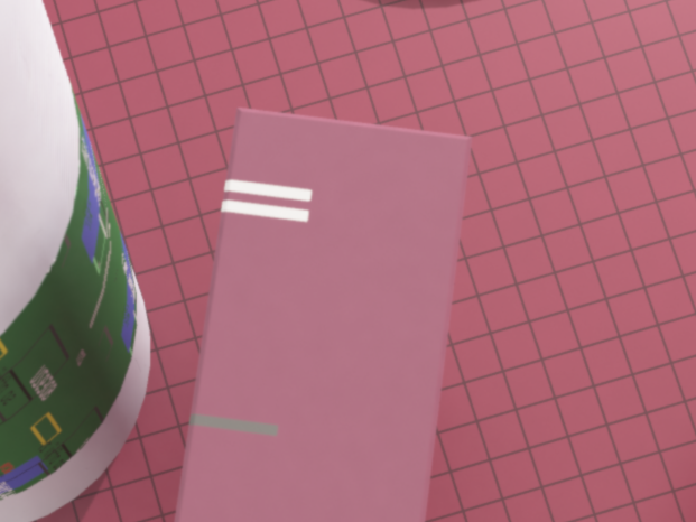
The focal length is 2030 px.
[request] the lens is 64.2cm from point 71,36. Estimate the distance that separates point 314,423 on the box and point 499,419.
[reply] 23.4cm
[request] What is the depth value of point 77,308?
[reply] 46.3cm
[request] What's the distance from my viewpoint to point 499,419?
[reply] 61.3cm
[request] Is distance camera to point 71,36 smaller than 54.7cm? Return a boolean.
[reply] false
